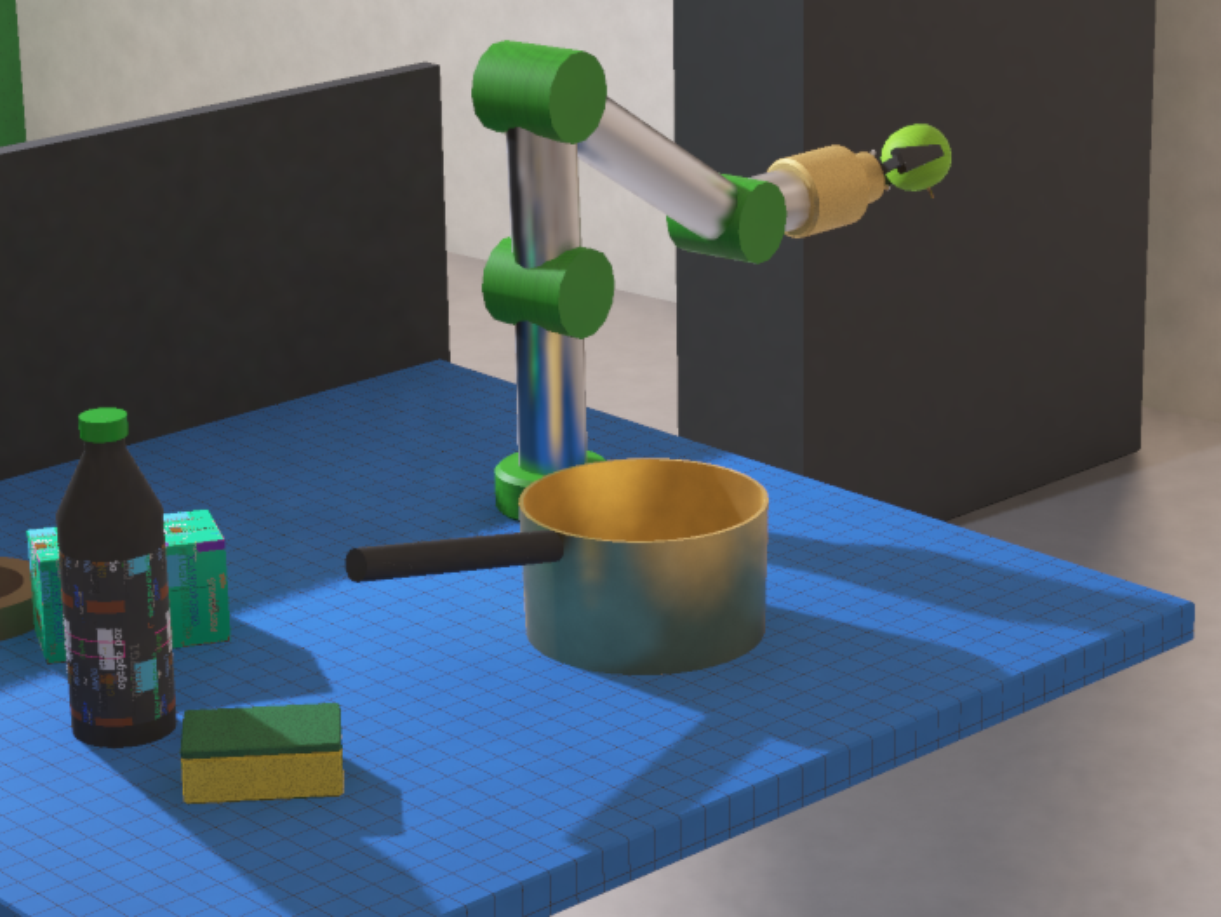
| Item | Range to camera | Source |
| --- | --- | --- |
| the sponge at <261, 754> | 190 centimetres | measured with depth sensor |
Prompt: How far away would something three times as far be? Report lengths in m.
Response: 5.7 m

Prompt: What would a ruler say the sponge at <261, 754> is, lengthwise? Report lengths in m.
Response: about 0.1 m

